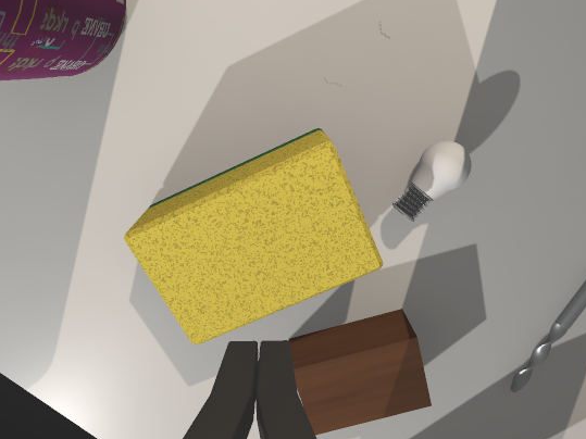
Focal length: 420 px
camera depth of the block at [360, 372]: 8.5 inches
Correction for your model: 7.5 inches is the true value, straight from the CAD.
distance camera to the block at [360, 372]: 7.5 inches
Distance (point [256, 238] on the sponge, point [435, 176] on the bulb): 2.9 inches
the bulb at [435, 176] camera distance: 6.6 inches
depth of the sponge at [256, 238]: 6 inches
